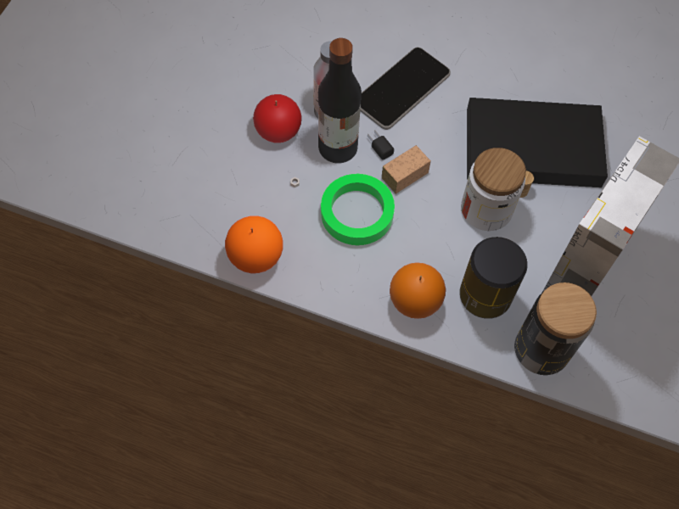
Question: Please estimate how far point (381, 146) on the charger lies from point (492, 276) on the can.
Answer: approximately 30.3 cm

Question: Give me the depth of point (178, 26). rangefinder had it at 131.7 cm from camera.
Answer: 131.7 cm

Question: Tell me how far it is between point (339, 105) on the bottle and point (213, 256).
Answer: approximately 25.4 cm

